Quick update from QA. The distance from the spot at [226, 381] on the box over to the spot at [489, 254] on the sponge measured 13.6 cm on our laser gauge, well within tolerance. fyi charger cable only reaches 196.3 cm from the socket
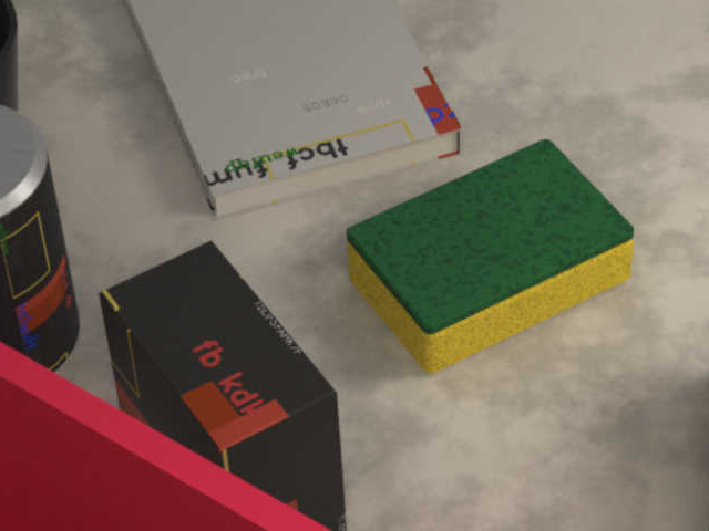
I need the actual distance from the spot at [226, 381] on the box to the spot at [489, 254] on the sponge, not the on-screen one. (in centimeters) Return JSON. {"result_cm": 13.6}
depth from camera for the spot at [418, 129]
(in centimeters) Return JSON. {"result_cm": 83.8}
